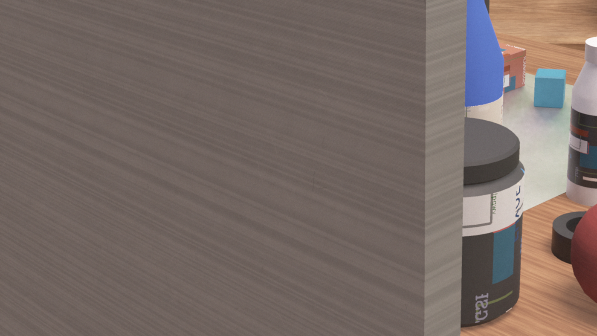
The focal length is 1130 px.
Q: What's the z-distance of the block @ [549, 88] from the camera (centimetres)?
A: 105.3 centimetres
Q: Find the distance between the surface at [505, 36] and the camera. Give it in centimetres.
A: 128.7 centimetres
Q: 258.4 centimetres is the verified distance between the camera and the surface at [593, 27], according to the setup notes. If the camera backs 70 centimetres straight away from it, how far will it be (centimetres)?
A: 328.4 centimetres
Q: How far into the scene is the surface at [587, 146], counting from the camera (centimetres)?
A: 84.1 centimetres
